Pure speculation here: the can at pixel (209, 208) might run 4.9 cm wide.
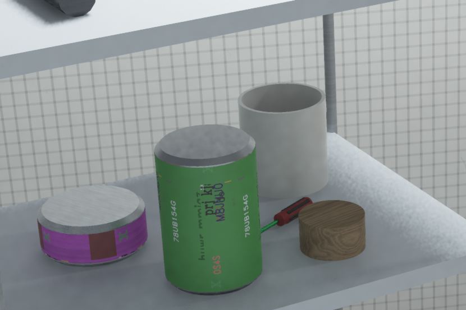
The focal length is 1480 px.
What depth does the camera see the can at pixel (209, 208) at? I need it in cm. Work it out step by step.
Physical size ≈ 7.3 cm
Opposite edges: (159, 212), (258, 207)
Apparent size = √((258 - 159)² + (212 - 207)²) = 99 px
Depth = focal length × physical size / apparent size = 1480 × 7.3 / 99 = 109.1 cm
